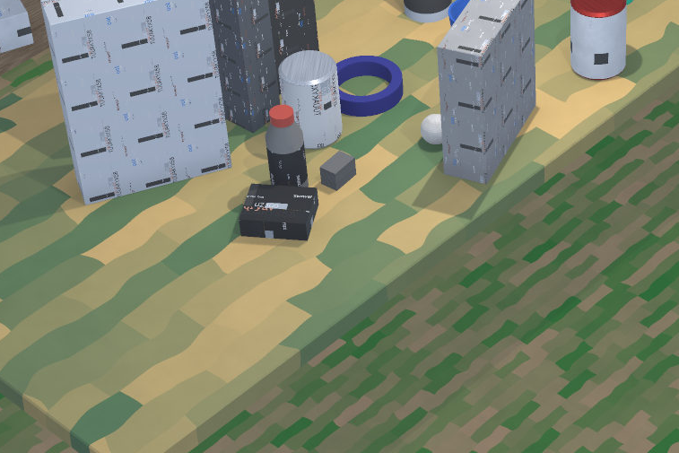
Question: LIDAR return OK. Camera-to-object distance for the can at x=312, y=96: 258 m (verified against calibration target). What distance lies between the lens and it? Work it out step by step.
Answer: 258 m can't be right, so I'll go by the picture.
True span ≈ 7.2 cm
Opposite edges: (282, 102), (338, 96)
Apparent span = √((338 - 282)² + (102 - 96)²) = 56 px
Focal length ≈ 2030 px
Distance = focal length · true span / apparent span = 2030 · 7.2 / 56 = 261.0 cm
